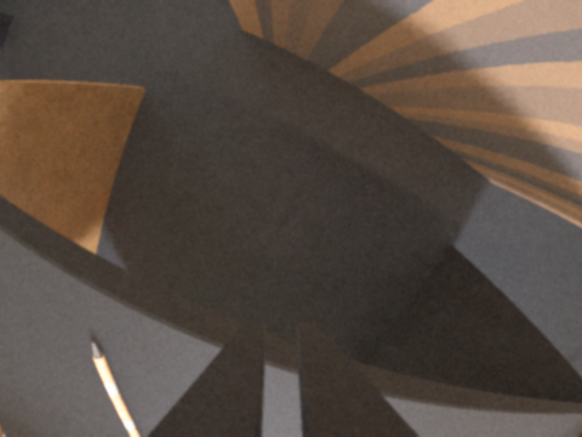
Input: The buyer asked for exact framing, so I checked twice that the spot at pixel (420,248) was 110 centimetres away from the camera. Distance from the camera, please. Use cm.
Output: 110 cm
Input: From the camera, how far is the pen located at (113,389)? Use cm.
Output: 16.7 cm
